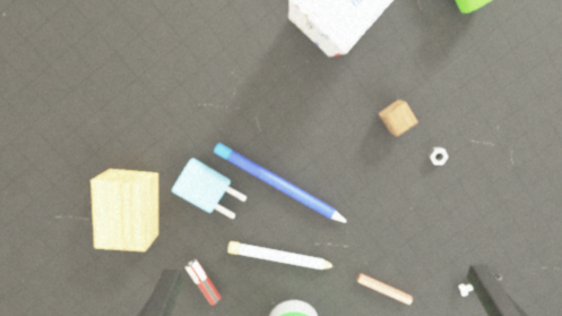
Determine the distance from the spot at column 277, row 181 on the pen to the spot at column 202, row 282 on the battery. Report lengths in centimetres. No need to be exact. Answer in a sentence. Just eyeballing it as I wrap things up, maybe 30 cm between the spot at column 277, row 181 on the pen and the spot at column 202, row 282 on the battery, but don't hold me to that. They're about 12 cm apart.
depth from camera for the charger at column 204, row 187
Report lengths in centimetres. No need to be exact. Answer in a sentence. The charger at column 204, row 187 sits about 29 cm away.
